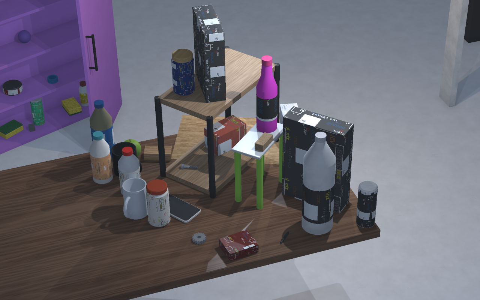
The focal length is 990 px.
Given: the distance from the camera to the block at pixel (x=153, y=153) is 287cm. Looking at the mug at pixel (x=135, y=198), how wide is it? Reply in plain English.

The mug at pixel (x=135, y=198) has a width of 6cm.

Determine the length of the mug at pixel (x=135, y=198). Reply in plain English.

The longest visible dimension of the mug at pixel (x=135, y=198) is 11cm.

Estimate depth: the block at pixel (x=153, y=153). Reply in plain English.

Relative to the camera, the block at pixel (x=153, y=153) sits at a depth of 287cm.

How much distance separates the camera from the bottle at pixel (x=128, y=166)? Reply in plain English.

The camera sees the bottle at pixel (x=128, y=166) at a depth of 269cm.

